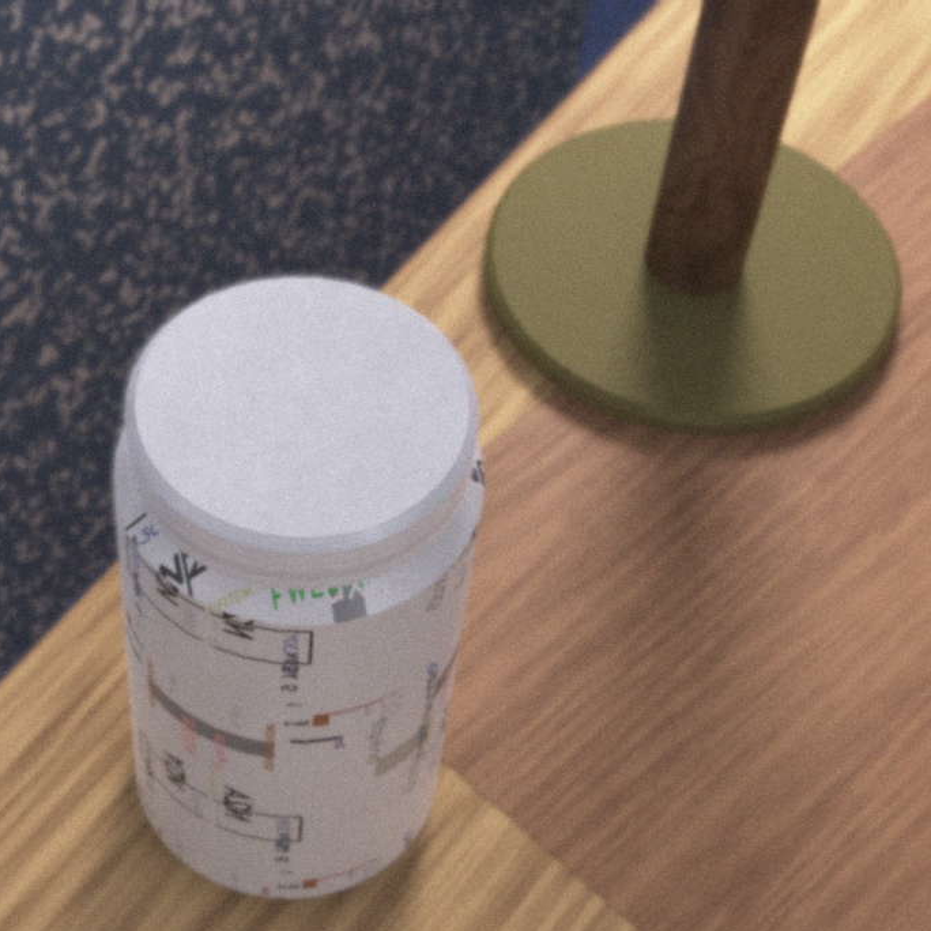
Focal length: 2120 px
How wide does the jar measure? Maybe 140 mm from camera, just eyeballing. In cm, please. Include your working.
Depth: about 39.6 cm
Opposite edges: (121, 588), (467, 588)
Apparent span = 467 - 121 = 346 px
Physical span = depth * apparent span / focal length = 39.6 * 346 / 2120 = 6.5 cm
